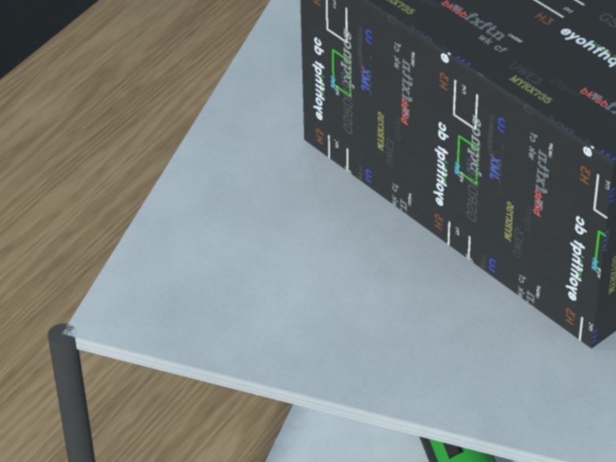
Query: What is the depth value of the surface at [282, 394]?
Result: Roughly 556 mm from the viewpoint.
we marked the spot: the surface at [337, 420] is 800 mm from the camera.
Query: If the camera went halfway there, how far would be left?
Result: It works out to 400 mm.
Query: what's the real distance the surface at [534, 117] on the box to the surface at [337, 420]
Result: I get 318 mm.
